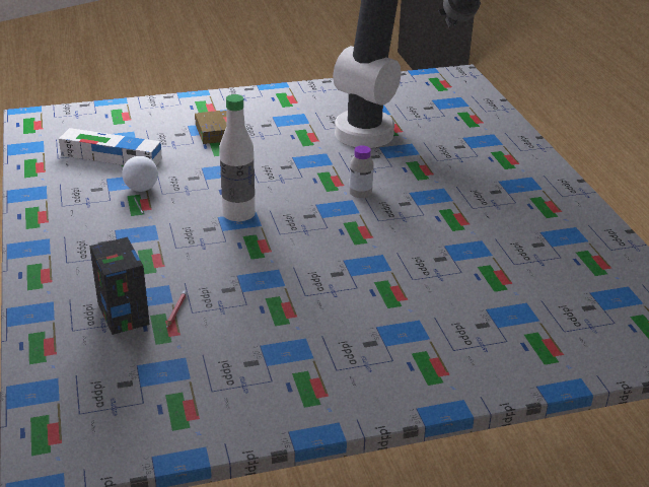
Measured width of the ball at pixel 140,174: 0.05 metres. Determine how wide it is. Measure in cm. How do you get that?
Physical span = 5.0 cm (your figure)
So the width is 5.0 cm.
